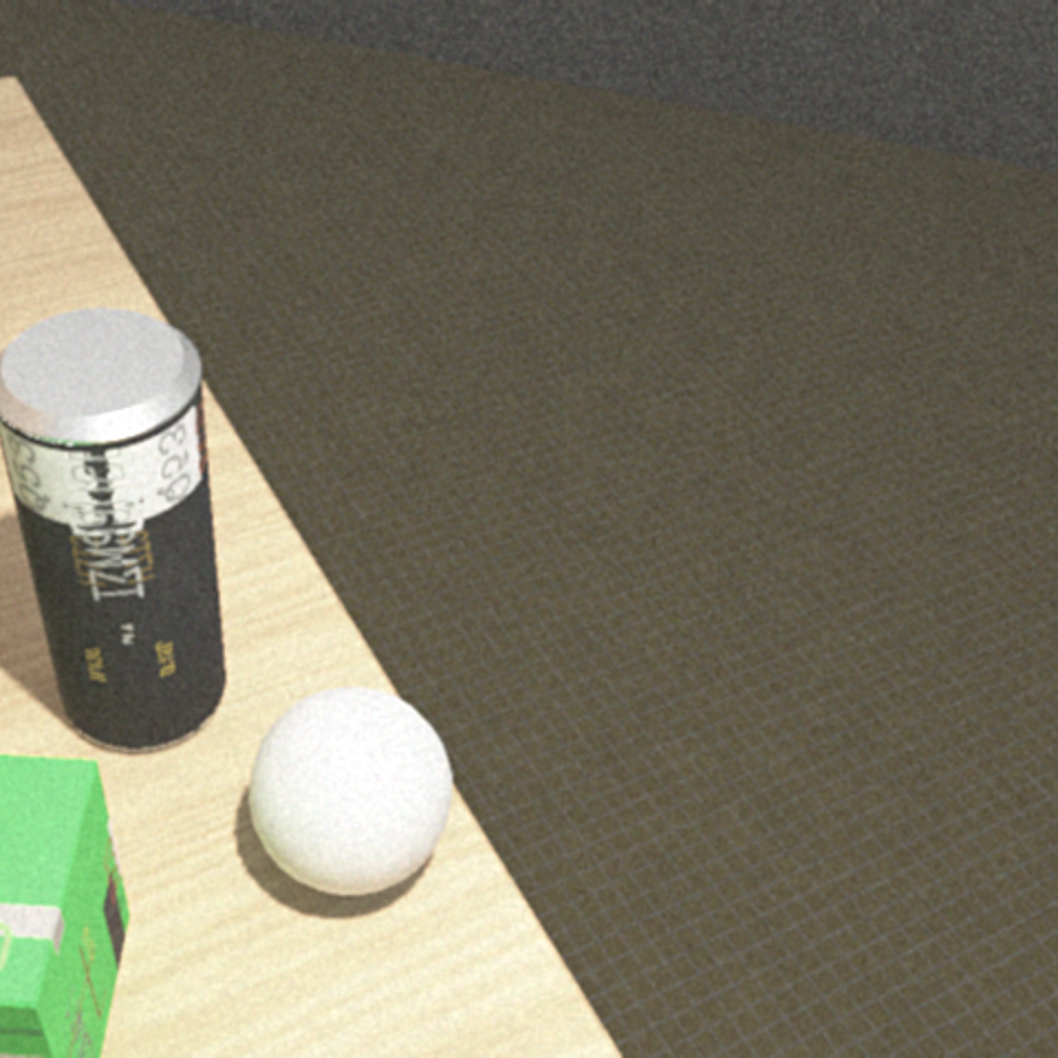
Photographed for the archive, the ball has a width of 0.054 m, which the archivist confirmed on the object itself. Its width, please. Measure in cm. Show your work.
Real size = 5.4 cm, as given
There's nothing to calculate: the width is 5.4 cm.
